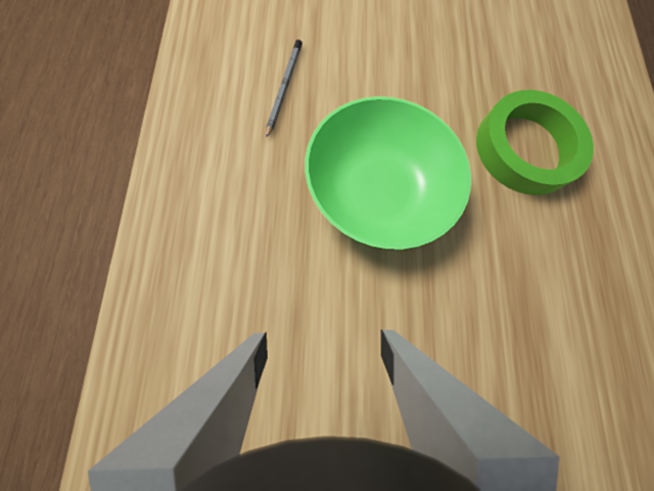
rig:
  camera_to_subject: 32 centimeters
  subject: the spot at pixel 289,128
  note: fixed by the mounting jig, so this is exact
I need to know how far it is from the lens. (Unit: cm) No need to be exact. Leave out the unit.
32
